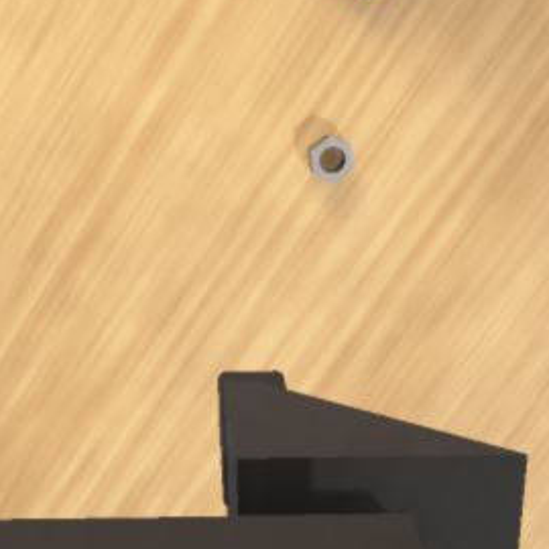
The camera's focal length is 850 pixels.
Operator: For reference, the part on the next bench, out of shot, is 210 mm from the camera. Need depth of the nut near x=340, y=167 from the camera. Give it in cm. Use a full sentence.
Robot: The z-distance from the camera to the nut near x=340, y=167 is 33.8 centimetres.
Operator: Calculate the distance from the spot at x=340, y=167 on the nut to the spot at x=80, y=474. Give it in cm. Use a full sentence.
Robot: As the crow flies, the spot at x=340, y=167 on the nut to the spot at x=80, y=474 is 17.3 centimetres.
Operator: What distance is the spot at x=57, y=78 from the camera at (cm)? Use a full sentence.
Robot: The spot at x=57, y=78 sits 31.9 centimetres from the camera.
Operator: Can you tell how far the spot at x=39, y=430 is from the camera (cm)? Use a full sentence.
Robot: The range from the camera to the spot at x=39, y=430 is 36.1 centimetres.
